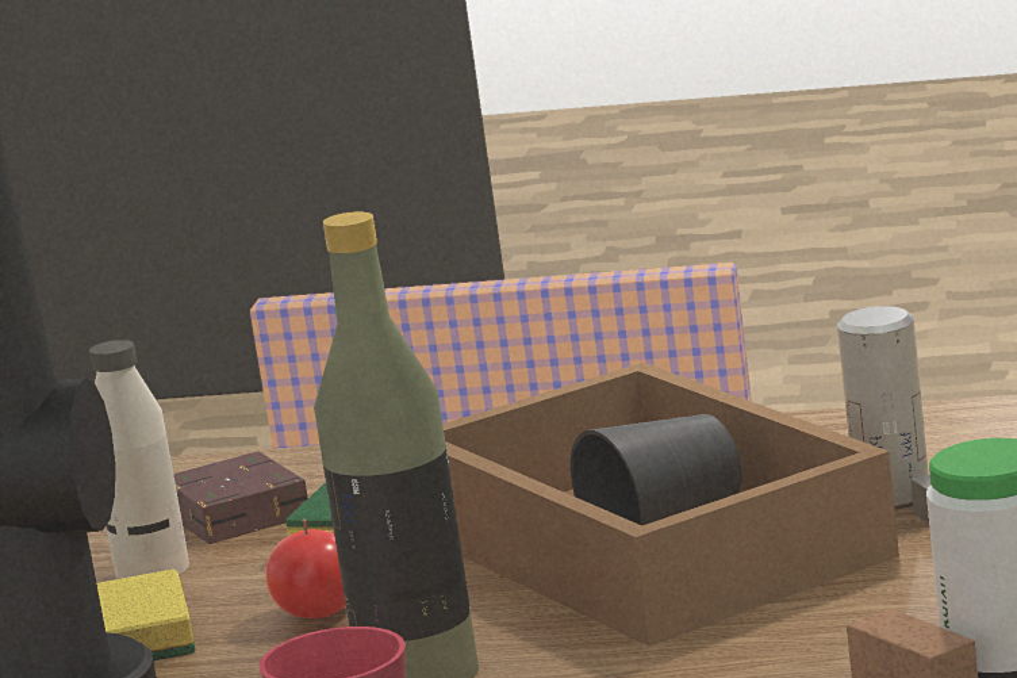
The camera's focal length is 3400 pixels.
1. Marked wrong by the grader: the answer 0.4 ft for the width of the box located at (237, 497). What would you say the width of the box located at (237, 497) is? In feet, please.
Approximately 0.3 ft
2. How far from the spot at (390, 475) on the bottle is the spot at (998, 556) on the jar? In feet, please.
Approximately 1.2 ft
